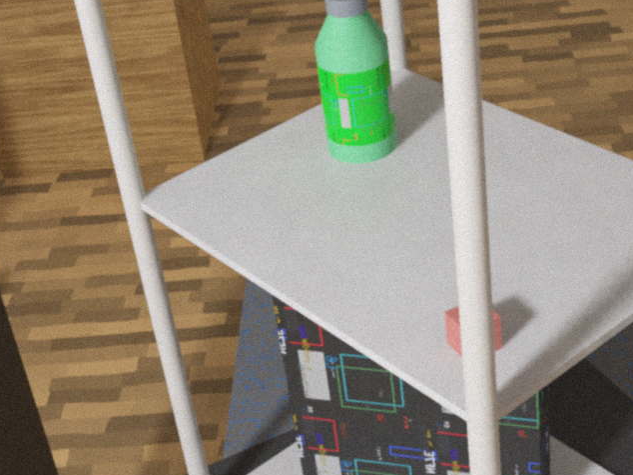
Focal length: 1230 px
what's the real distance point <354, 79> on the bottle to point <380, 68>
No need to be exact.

roughly 2 cm

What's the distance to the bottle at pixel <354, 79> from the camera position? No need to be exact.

roughly 88 cm

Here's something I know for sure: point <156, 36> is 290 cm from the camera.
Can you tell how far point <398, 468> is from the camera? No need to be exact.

roughly 109 cm

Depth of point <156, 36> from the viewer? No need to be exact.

290 cm

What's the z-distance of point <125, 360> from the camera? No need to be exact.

roughly 247 cm

